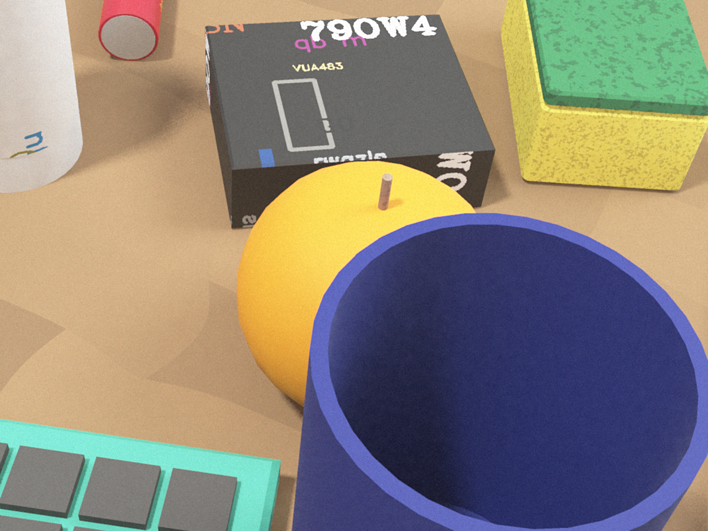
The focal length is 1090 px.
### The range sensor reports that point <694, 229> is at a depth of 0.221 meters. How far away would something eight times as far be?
1.768 meters.

